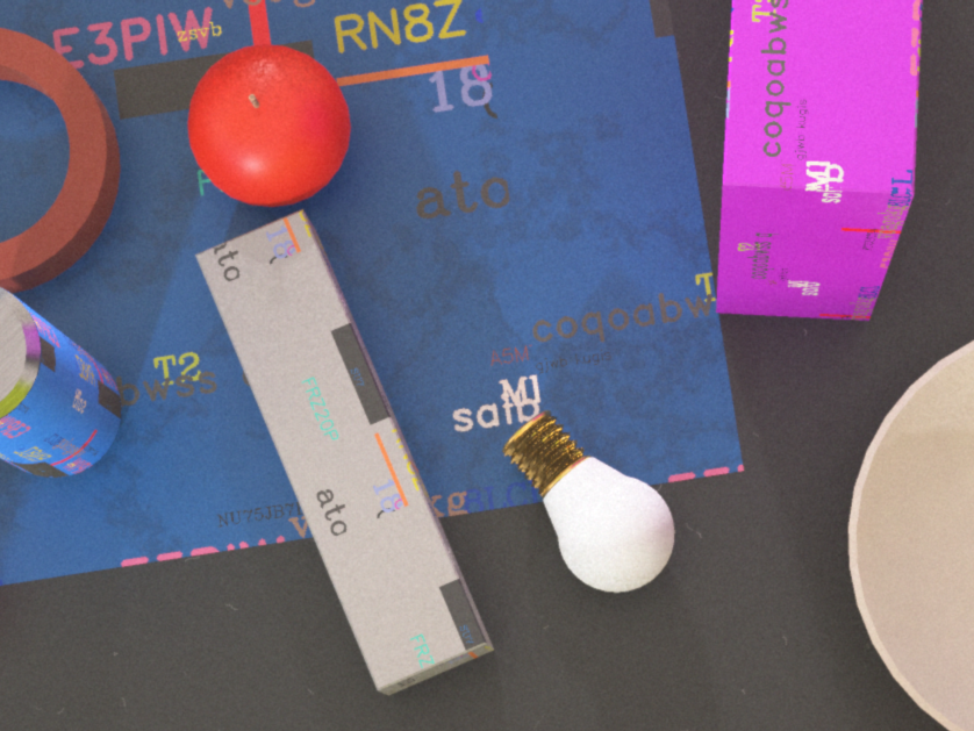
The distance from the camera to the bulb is 95.6 cm.
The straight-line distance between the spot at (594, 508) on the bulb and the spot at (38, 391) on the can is 21.2 cm.
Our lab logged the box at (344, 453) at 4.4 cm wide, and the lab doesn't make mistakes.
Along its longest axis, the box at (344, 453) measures 17.7 cm.
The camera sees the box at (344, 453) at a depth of 90.9 cm.
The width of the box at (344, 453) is 4.4 cm.
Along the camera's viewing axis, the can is 83.2 cm out.
